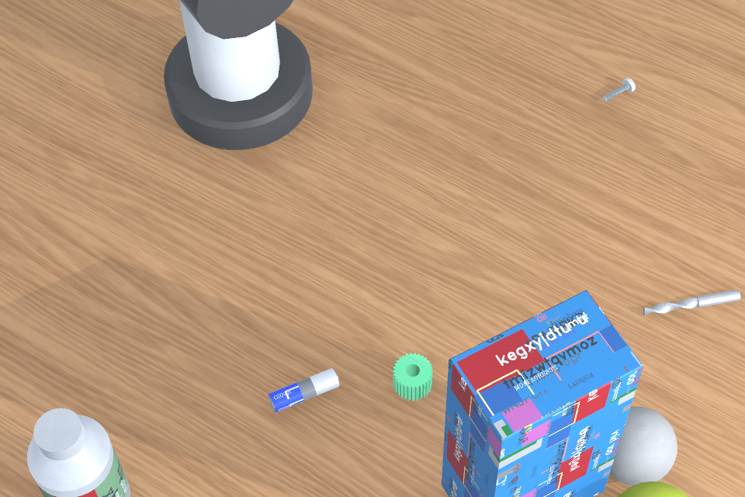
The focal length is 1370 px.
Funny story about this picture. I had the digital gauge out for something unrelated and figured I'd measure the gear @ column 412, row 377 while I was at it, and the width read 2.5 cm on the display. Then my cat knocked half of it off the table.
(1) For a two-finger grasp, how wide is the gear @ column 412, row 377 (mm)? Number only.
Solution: 25
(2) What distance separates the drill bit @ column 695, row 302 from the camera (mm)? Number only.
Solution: 942
